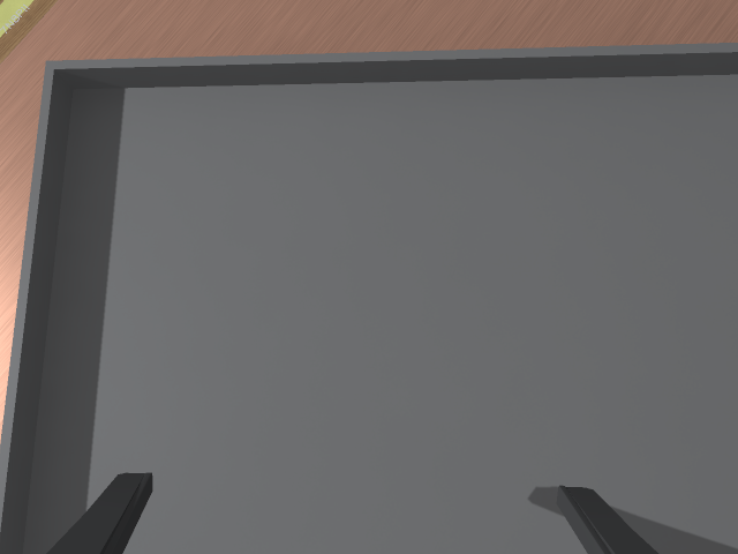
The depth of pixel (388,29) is 24.7 centimeters.
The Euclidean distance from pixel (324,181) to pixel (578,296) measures 9.4 centimeters.
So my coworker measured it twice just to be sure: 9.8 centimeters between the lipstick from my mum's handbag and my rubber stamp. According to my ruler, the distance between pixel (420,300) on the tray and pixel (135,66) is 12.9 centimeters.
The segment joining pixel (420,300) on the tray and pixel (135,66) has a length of 12.9 centimeters.
